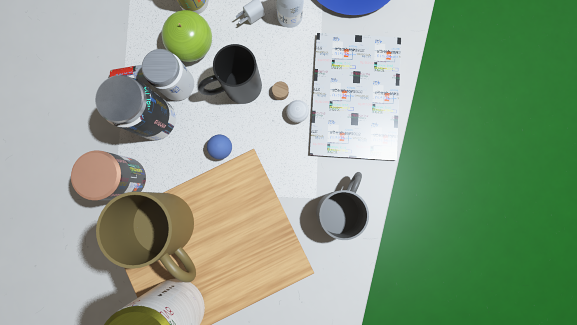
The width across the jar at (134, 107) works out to 69 mm.
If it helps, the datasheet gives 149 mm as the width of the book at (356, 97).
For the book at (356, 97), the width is 149 mm.
